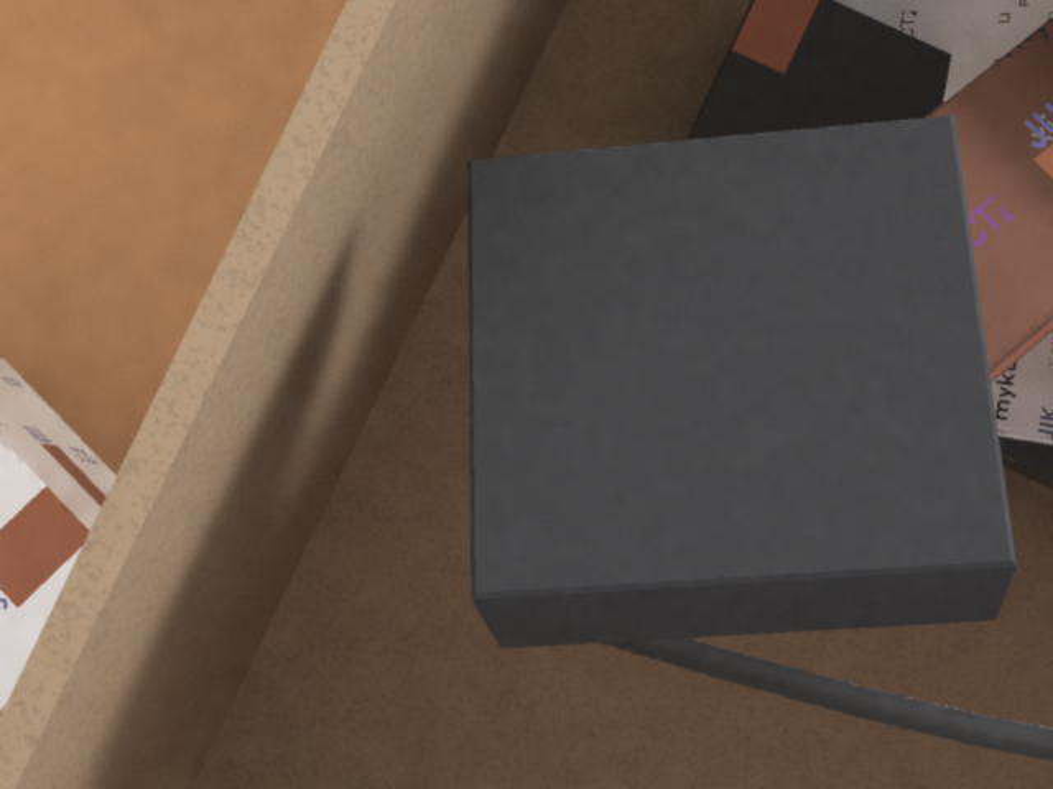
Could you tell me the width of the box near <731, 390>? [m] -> approximately 0.081 metres
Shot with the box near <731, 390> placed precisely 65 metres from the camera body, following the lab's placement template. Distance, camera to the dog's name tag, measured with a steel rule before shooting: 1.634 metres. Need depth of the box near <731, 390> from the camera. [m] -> That 65 metres doesn't fit this picture. I'd estimate 0.271 metres.
